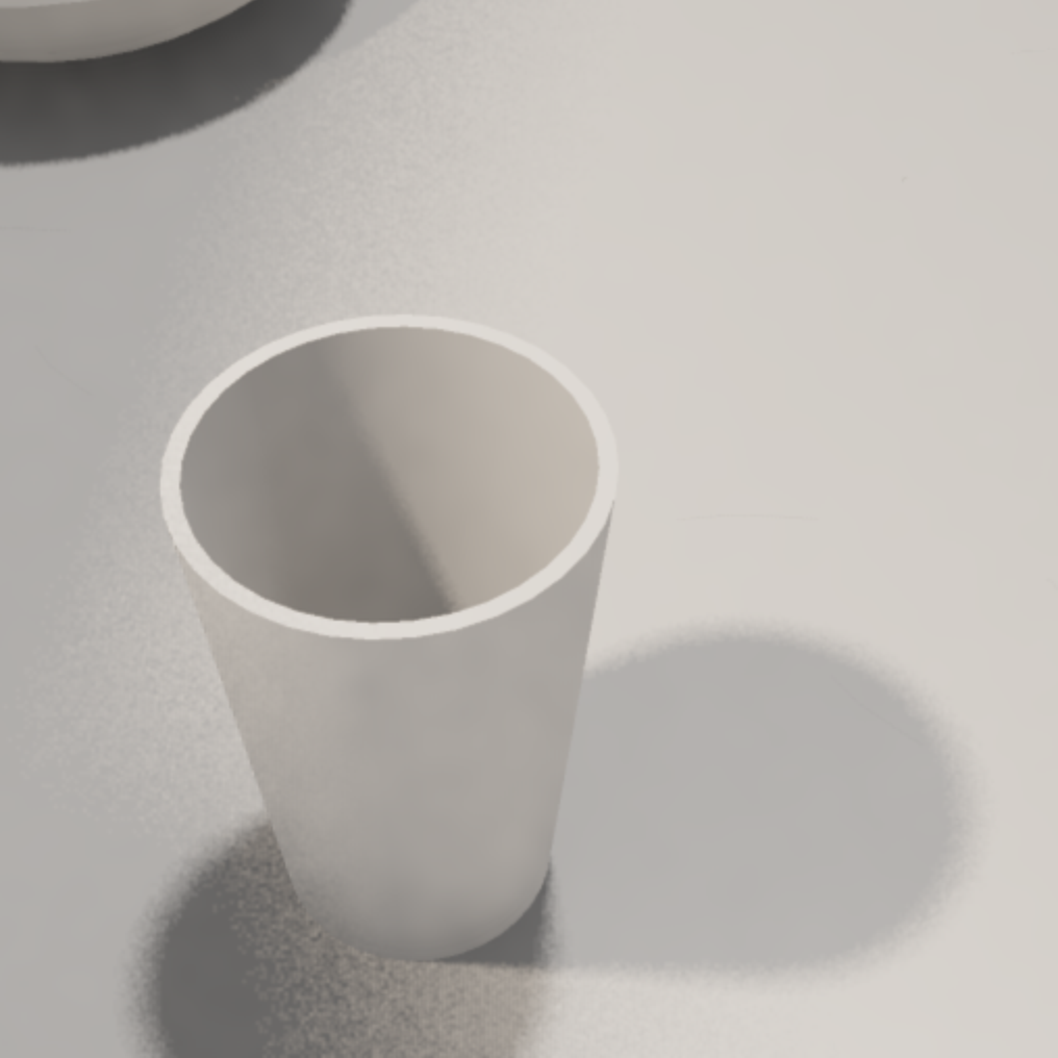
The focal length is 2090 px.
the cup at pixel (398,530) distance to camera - 0.378 meters
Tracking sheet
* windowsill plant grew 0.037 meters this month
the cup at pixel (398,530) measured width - 0.064 meters
